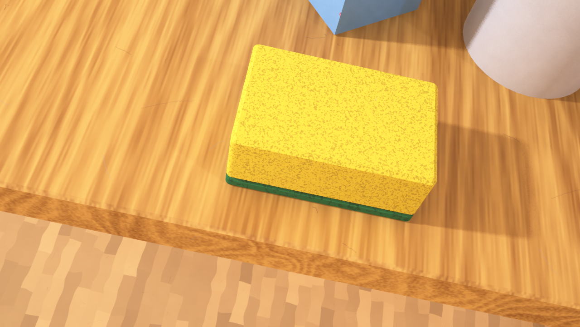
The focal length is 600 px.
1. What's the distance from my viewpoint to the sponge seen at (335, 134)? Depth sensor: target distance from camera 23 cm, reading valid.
23 cm.
